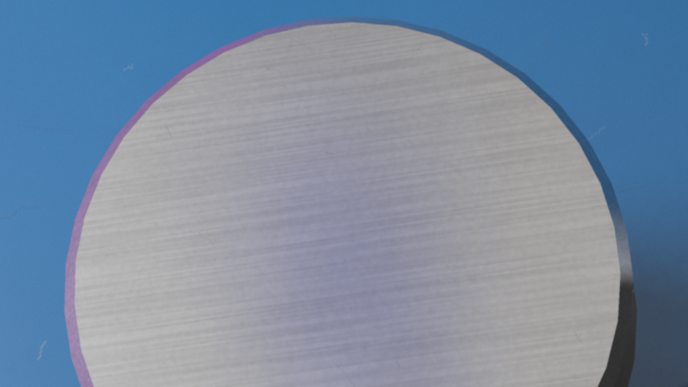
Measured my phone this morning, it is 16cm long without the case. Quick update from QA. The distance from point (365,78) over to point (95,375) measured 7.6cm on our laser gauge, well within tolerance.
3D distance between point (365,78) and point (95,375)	7.6cm
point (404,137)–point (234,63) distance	3.7cm
